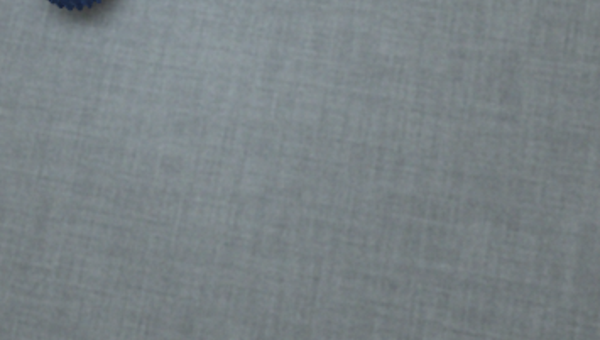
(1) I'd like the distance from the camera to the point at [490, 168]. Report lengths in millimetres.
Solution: 255
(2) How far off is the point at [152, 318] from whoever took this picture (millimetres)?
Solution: 256
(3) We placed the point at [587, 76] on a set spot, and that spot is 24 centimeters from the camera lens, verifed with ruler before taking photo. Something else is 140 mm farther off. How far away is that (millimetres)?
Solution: 380
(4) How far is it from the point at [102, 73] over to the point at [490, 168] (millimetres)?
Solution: 111
